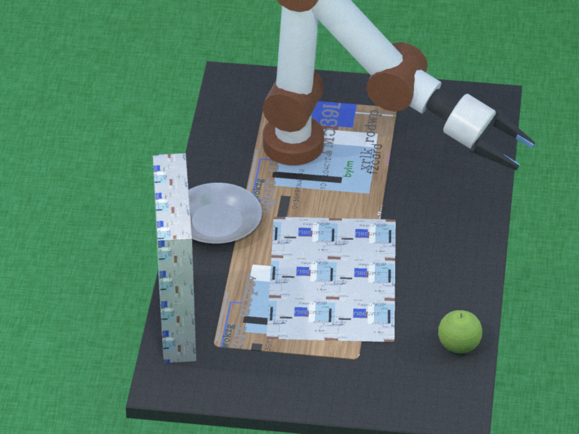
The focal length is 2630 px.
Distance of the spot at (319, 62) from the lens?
20.8 feet
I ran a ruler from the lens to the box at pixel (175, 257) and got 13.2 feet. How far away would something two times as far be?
26.4 feet
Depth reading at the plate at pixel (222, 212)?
14.5 feet
